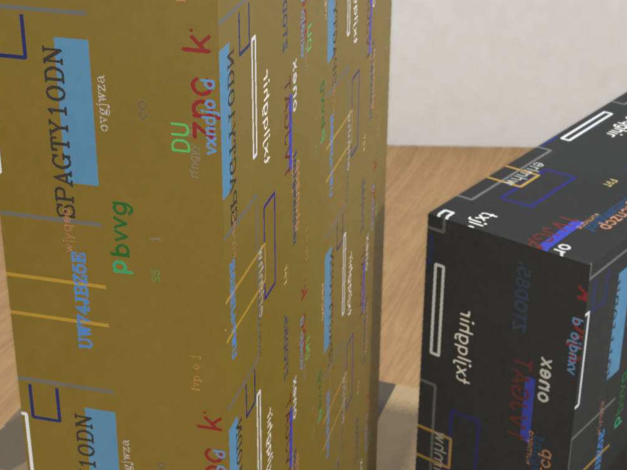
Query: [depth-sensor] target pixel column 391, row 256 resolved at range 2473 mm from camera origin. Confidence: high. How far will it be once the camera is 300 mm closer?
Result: 2173 mm.
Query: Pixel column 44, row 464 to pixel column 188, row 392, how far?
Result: Approx. 50 mm.
